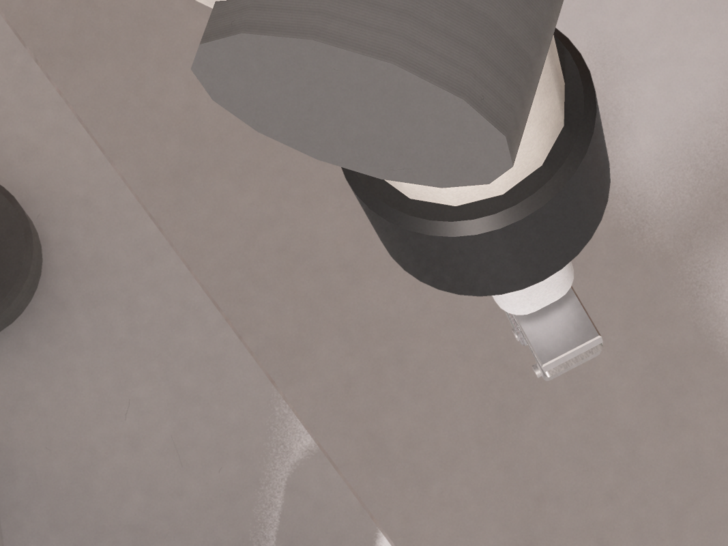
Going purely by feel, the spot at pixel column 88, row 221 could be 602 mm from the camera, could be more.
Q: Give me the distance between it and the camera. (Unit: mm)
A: 832 mm.
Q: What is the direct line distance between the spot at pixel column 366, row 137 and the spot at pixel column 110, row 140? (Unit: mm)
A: 1314 mm.
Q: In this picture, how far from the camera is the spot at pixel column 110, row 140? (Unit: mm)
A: 1593 mm.
